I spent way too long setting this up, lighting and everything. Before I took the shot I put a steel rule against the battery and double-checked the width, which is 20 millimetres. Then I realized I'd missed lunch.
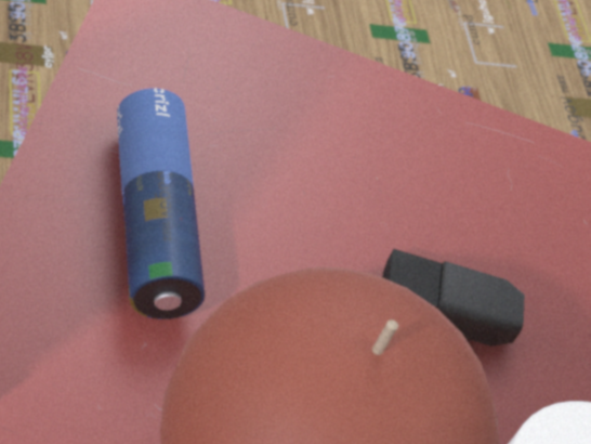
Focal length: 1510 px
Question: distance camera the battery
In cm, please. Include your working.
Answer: Actual span ≈ 2.0 cm (from the question)
Endpoints: (124, 207), (194, 200)
Apparent span = sqrt((194 - 124)^2 + (207 - 200)^2) = 70 px
Depth = focal length * actual span / apparent span = 1510 * 2.0 / 70 = 43.1 cm
